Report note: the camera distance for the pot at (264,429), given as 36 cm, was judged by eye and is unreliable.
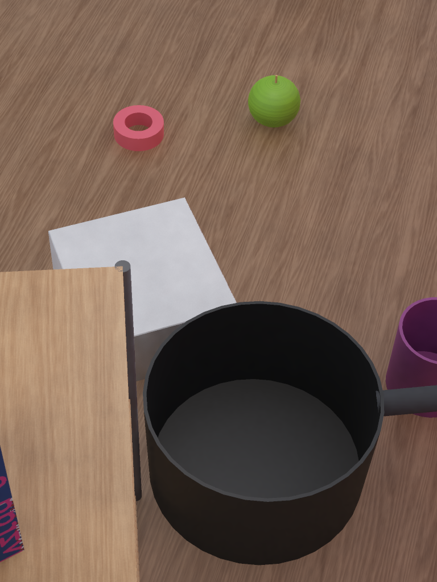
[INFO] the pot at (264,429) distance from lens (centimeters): 102
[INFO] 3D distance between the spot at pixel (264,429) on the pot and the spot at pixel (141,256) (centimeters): 20.4
